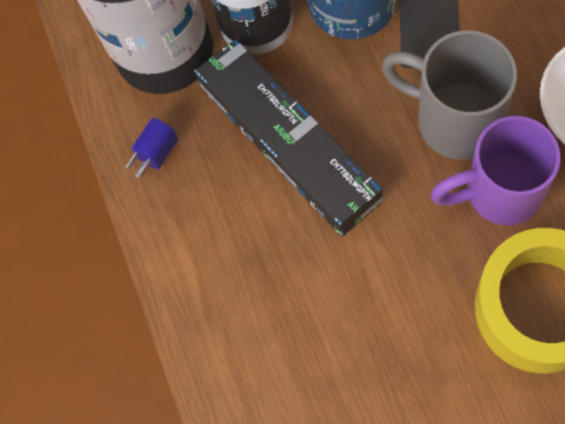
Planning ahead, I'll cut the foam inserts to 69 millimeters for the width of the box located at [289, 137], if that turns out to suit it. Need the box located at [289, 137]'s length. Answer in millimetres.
~191 millimeters

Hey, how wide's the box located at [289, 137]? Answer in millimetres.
~50 millimeters

